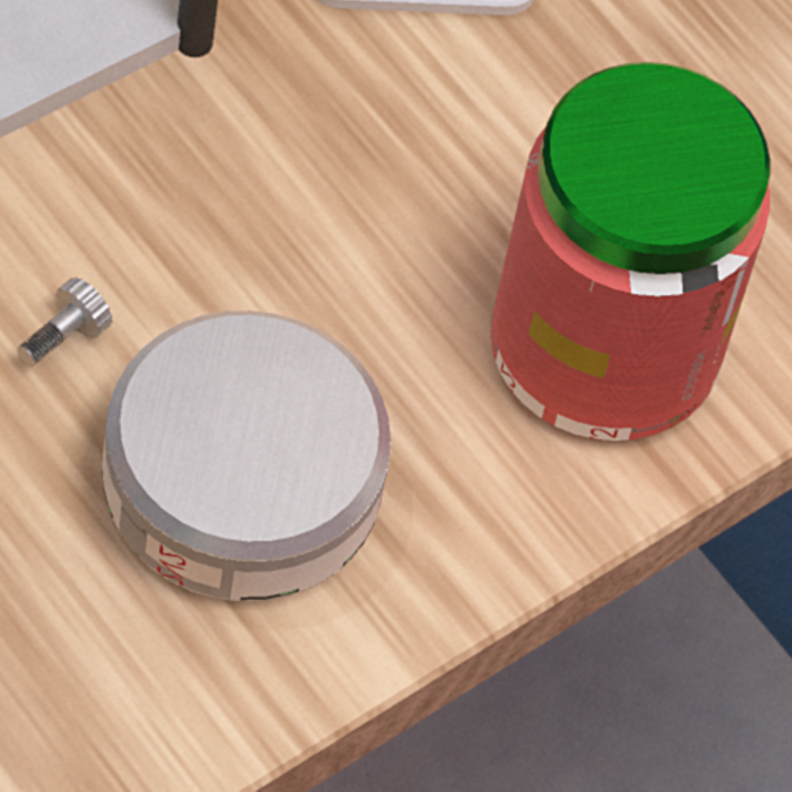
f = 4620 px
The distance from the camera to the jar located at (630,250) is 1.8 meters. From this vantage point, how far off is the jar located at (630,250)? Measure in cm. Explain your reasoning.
Depth ≈ 180.0 cm (from the question)
No estimate is needed, so the answer is 180.0 cm.
